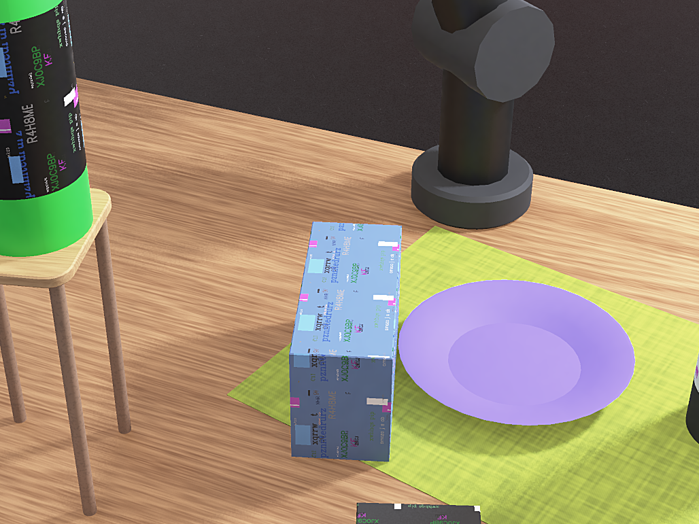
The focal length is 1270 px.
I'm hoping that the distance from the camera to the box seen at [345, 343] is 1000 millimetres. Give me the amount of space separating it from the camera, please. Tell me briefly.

870 millimetres.

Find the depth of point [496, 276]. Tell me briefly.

Roughly 1103 millimetres from the viewpoint.

